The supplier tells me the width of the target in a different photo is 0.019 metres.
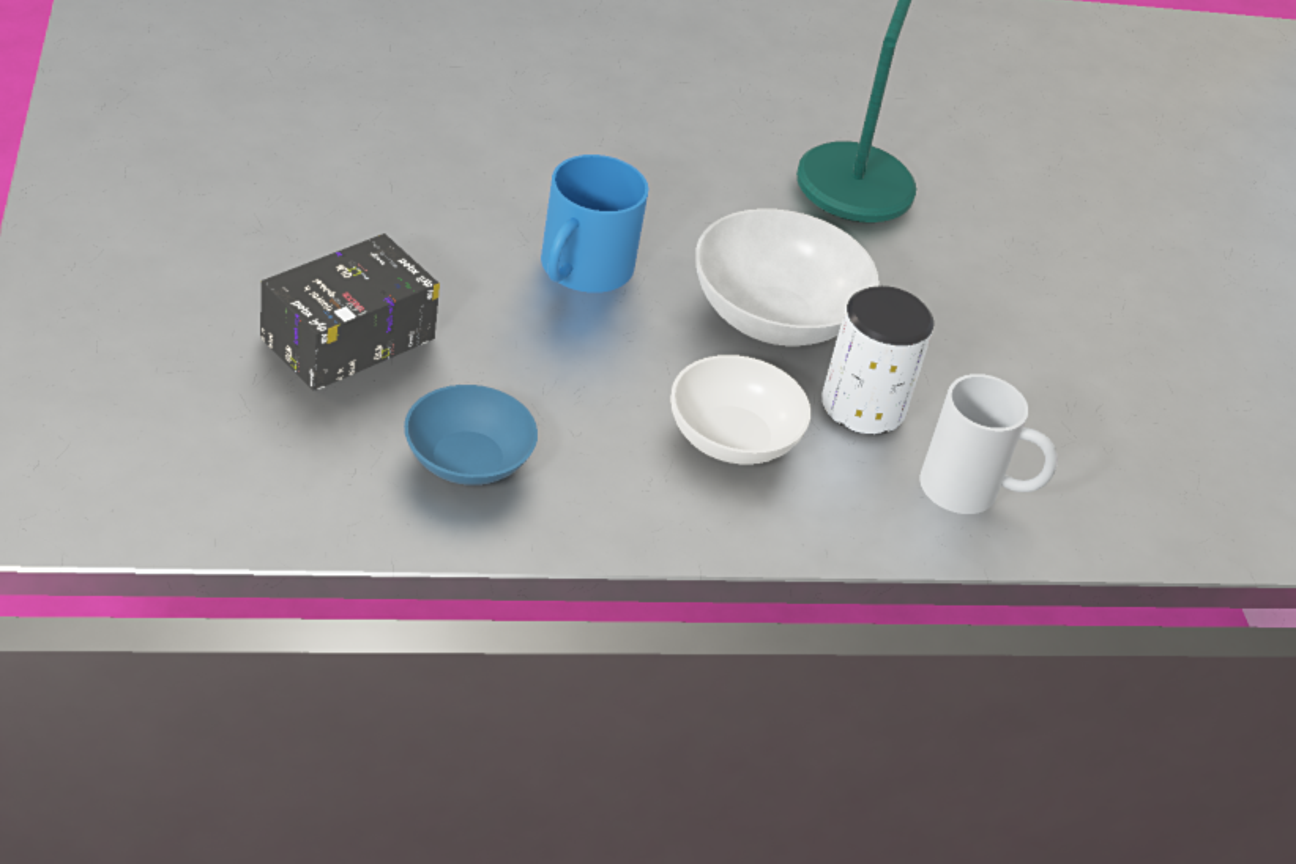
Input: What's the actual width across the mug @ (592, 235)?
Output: 0.08 metres
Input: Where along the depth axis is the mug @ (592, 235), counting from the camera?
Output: 1.66 metres
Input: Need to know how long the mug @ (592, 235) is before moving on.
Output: 0.12 metres
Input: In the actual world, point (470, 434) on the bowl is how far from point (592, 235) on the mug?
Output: 0.22 metres
